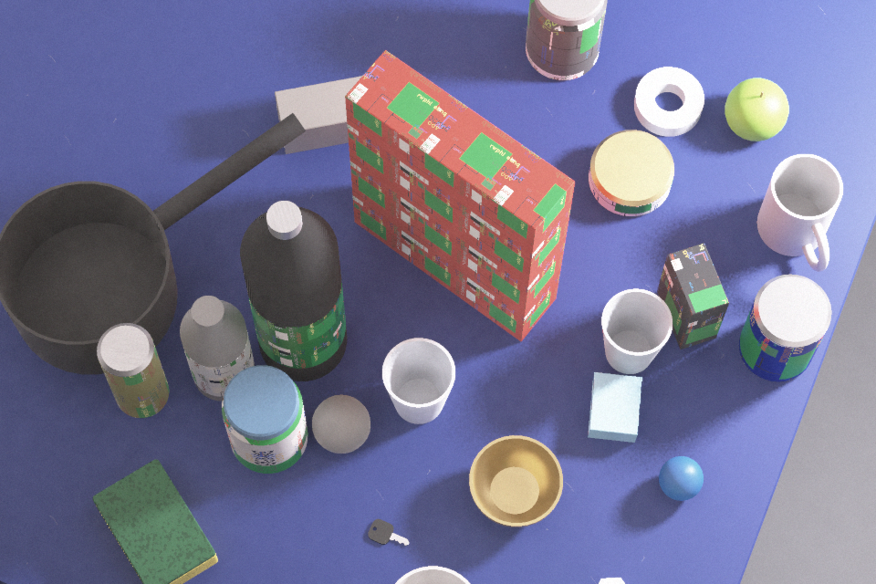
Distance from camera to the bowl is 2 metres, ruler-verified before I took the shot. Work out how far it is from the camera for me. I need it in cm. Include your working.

Distance ≈ 200.0 cm, as given
No estimate is needed, so the answer is 200.0 cm.
